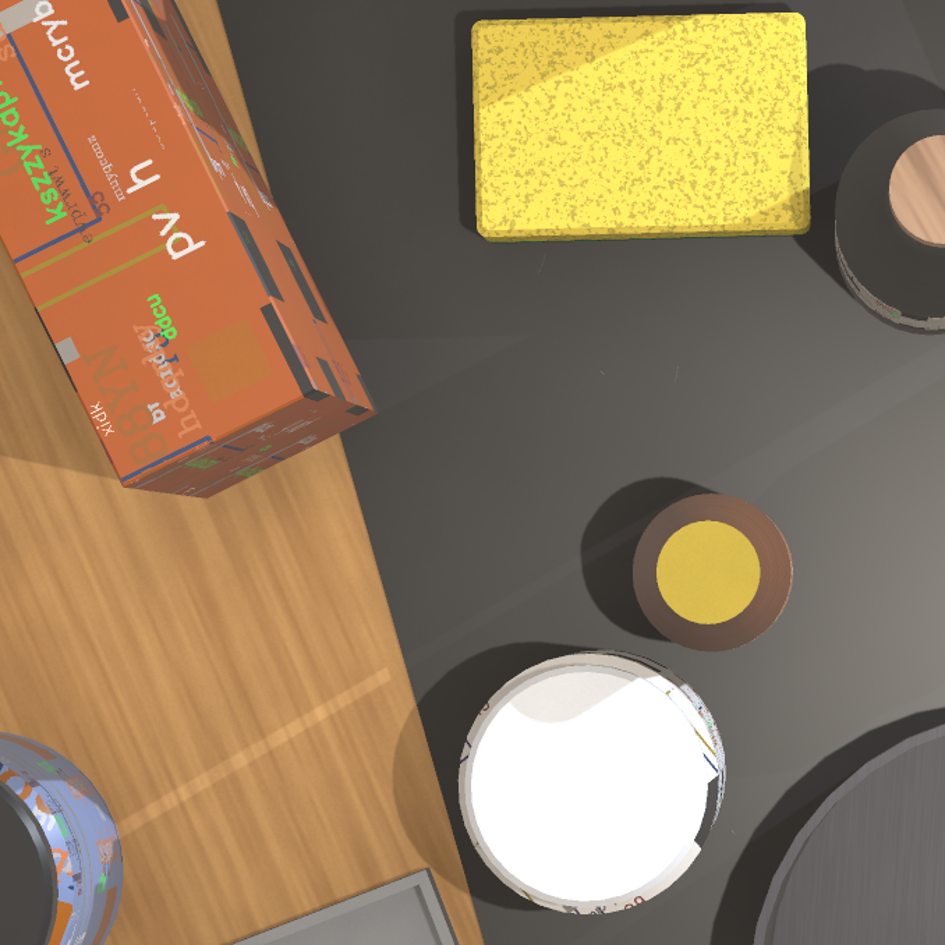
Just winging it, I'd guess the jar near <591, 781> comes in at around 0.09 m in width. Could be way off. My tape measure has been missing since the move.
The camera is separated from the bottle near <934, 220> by 1.55 m.
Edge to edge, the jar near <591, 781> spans 0.08 m.
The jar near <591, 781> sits 1.65 m from the camera.
